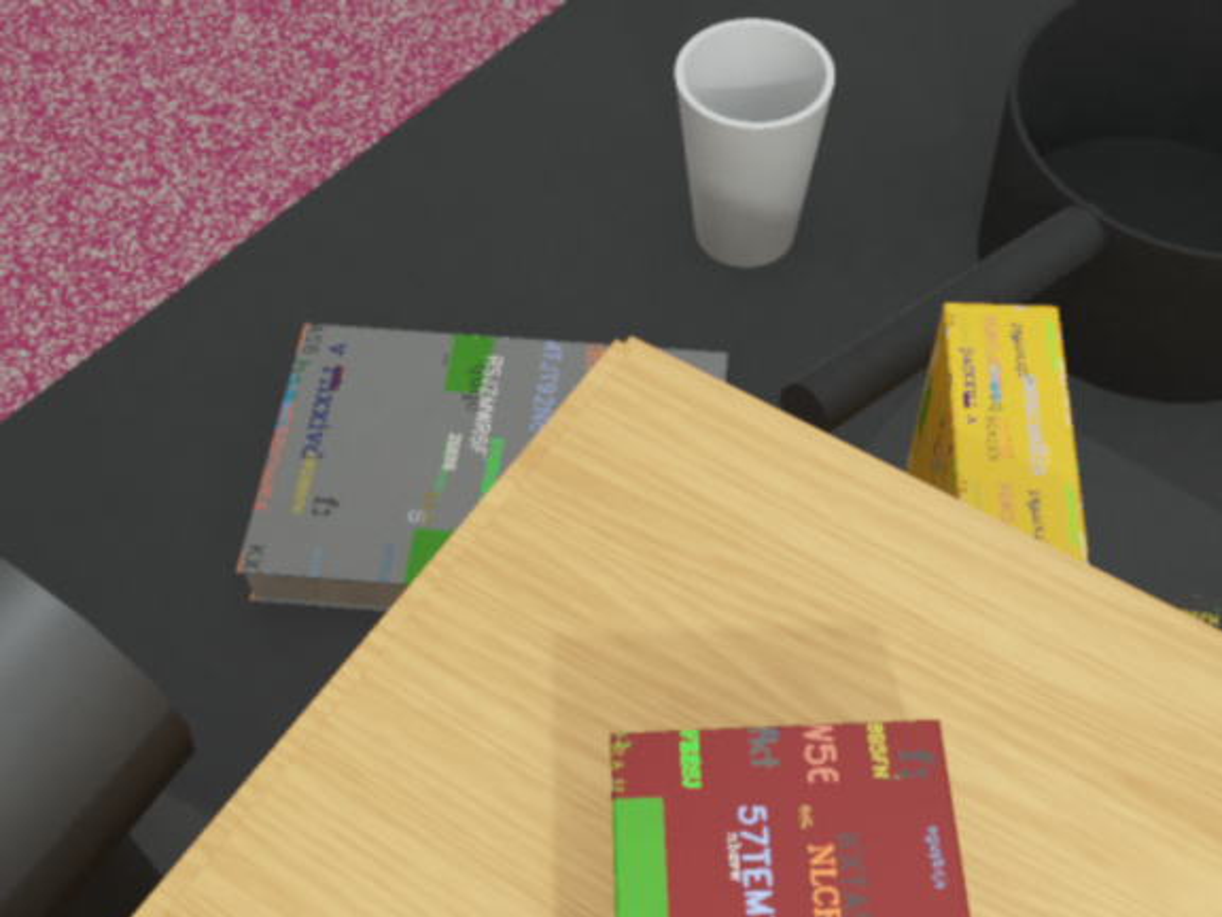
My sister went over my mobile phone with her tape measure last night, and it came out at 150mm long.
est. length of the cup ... 106mm
